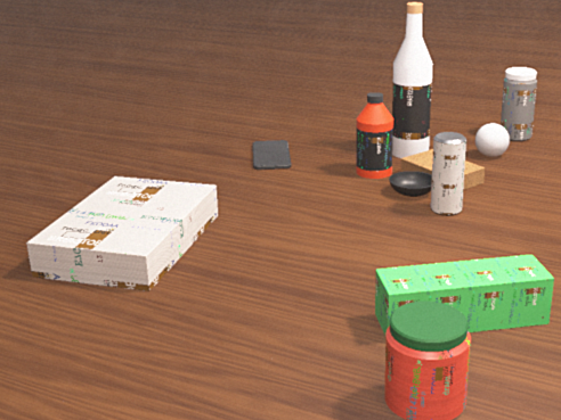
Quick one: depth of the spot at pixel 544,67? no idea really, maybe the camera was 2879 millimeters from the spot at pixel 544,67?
Depth: 2270 millimeters.
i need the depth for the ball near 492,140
Estimated at 1576 millimeters.
